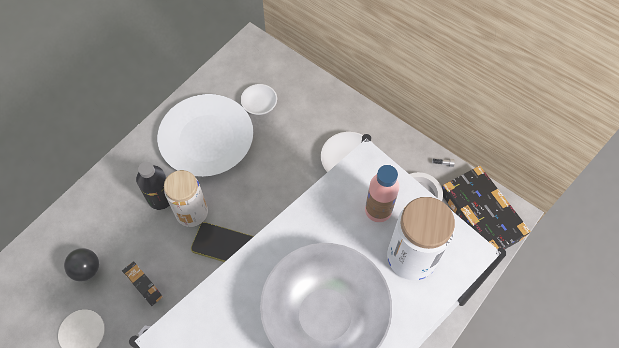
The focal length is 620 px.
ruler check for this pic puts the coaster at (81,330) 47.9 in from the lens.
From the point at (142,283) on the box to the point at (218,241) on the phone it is 7.2 in.
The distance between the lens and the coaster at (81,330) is 47.9 in.
